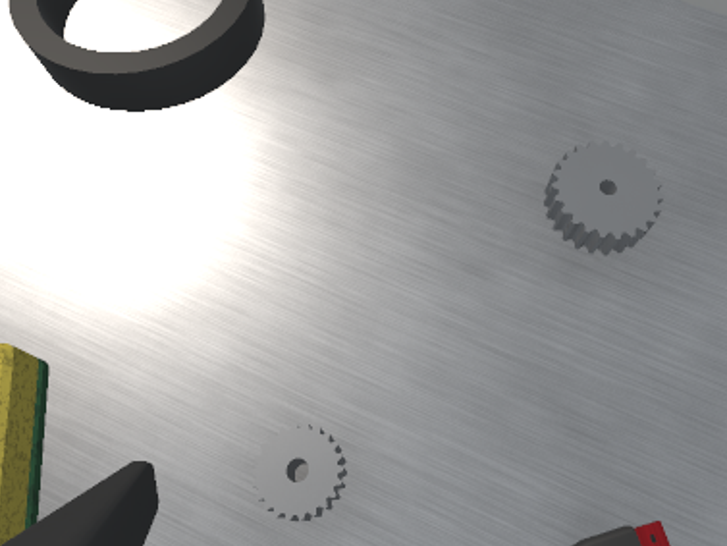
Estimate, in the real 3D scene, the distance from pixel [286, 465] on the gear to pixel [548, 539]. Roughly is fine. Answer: approx. 8 centimeters
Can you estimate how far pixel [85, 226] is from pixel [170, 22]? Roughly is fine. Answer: approx. 10 centimeters
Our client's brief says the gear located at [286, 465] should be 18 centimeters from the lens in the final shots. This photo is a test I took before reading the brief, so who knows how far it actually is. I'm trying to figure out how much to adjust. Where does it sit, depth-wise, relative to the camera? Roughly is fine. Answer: approx. 19 centimeters
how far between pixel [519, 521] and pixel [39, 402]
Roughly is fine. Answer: approx. 16 centimeters
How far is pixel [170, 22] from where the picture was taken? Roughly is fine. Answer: approx. 28 centimeters
